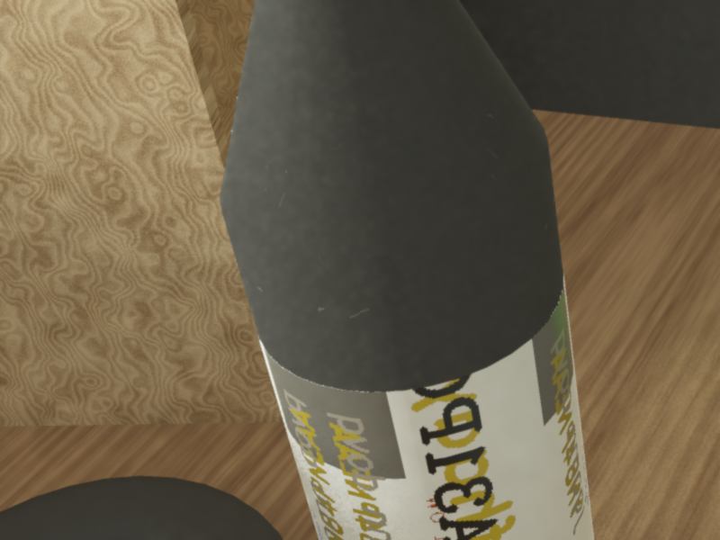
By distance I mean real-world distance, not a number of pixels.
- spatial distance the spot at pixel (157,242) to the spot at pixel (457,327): 22.3 cm
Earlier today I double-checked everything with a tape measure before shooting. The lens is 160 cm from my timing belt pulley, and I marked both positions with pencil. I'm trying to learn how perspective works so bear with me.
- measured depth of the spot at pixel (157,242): 45 cm
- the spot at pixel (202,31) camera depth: 71.3 cm
